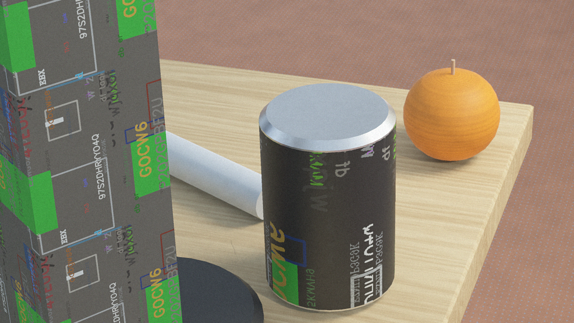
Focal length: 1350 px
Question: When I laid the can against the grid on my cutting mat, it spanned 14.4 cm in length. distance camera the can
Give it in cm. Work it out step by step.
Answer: True size = 14.4 cm, as given
Opposite edges: (327, 83), (327, 312)
Apparent size = 312 − 83 = 229 px
Distance from the camera = focal length × true size / apparent size = 1350 × 14.4 / 229 = 84.9 cm
